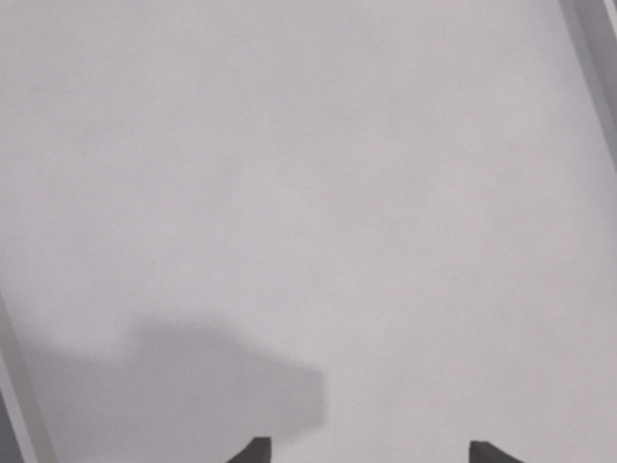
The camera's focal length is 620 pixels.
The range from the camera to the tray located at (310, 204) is 6.5 inches.
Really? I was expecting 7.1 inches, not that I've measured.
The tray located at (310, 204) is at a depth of 6.5 inches.
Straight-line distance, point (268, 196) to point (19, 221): 2.4 inches.
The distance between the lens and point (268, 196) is 6.4 inches.
